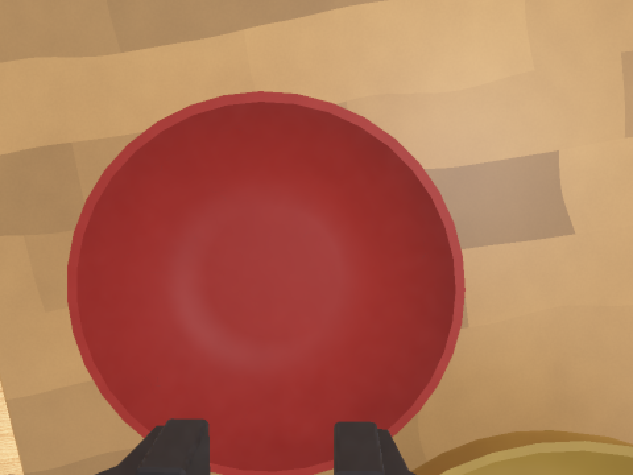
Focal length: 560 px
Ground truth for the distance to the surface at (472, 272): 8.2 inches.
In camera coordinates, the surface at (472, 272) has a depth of 8.2 inches.
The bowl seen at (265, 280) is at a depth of 8 inches.
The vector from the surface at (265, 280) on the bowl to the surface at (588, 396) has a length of 5.2 inches.
